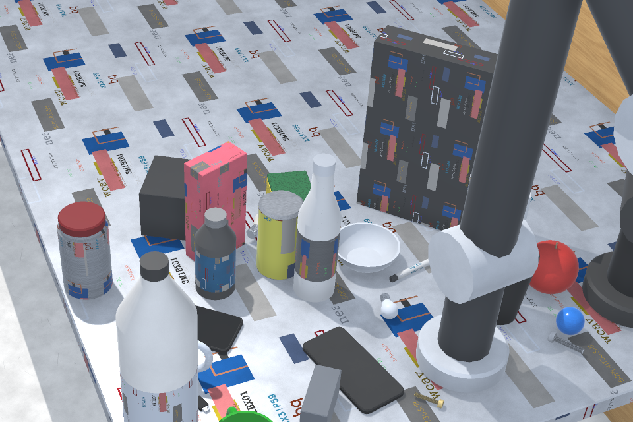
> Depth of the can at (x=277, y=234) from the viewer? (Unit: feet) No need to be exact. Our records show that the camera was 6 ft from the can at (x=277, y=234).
6
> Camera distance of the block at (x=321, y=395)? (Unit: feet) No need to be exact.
5
